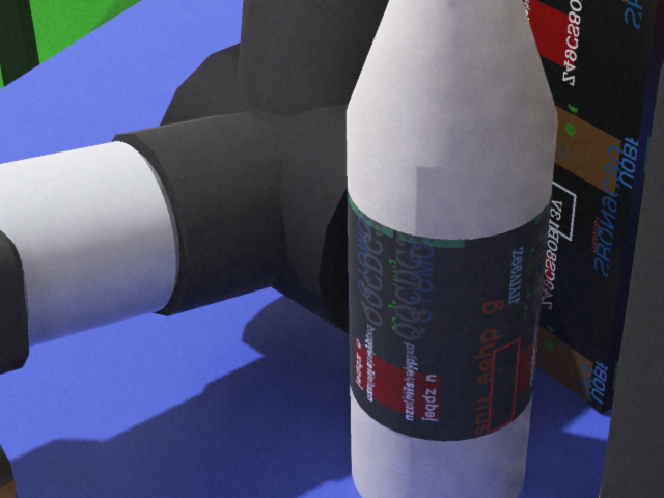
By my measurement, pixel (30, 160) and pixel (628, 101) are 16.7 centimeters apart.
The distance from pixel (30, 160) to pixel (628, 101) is 16.7 centimeters.
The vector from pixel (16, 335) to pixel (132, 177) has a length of 5.6 centimeters.
